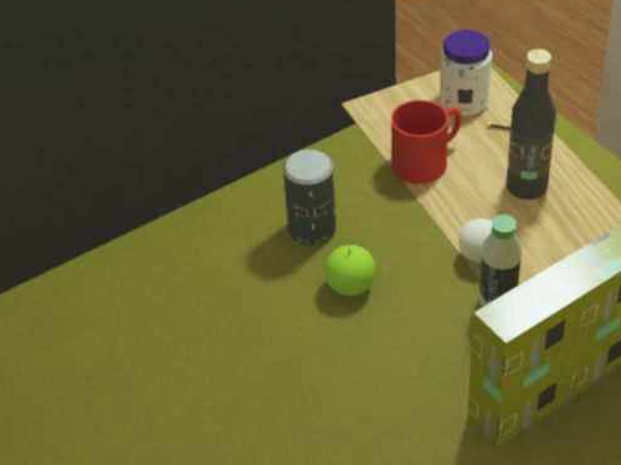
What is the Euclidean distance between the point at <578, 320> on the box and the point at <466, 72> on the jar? 0.54 meters.
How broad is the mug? 0.08 meters.
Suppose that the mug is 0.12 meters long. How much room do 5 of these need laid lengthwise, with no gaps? 0.6 meters.
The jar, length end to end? 0.13 meters.
